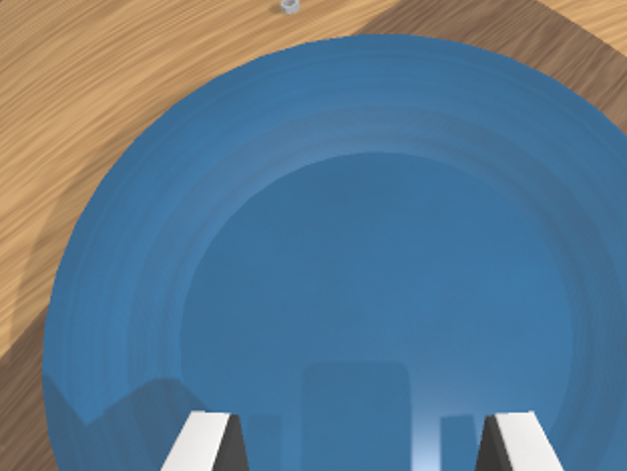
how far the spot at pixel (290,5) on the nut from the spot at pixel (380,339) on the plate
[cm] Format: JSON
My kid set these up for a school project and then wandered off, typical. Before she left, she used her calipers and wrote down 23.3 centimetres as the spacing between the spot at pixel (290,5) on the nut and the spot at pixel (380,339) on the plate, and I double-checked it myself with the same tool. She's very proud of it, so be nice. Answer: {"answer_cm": 23.3}
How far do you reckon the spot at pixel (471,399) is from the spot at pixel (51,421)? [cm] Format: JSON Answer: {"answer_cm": 18.5}
